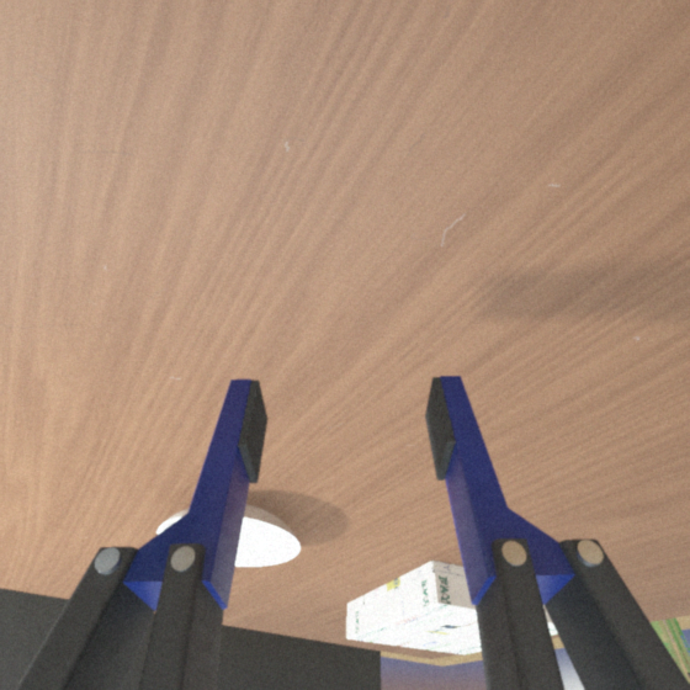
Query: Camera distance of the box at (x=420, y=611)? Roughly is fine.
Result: The depth is 34 centimeters.
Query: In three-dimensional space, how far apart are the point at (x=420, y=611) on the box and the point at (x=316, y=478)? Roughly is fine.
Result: It's about 19 centimeters.
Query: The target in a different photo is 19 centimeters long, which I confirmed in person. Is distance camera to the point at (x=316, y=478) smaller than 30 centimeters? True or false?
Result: true
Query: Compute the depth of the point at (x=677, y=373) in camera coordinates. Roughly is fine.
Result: Its depth is about 18 centimeters.
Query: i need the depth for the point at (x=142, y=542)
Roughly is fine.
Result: I'd estimate 34 centimeters.
